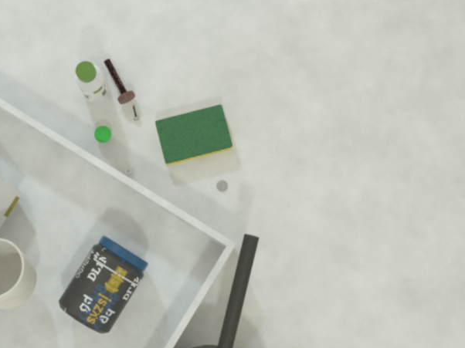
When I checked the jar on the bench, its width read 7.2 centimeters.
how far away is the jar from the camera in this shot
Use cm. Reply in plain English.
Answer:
The jar is at a depth of 88 centimetres.
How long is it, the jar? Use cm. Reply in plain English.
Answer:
The longest visible dimension of the jar is 10.3 centimetres.
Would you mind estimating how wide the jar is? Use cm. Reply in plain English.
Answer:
The jar measures 7.2 centimetres across.
